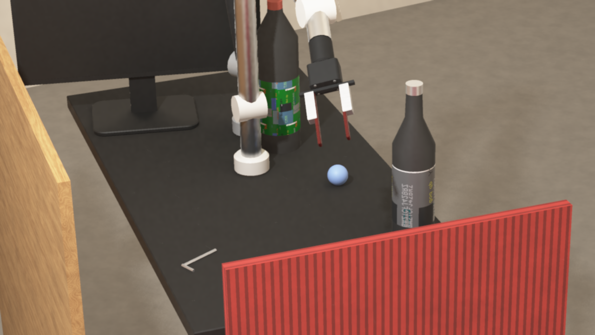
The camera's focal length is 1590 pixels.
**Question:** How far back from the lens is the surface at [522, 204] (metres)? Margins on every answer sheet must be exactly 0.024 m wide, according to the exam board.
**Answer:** 5.01 m

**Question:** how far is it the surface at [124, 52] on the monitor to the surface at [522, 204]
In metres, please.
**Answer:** 2.05 m

